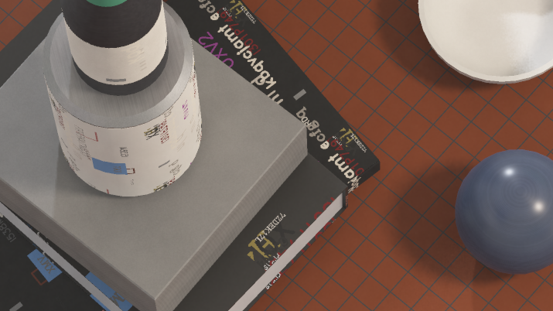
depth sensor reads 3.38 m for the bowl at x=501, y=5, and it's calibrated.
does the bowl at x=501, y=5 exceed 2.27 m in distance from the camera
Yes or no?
yes

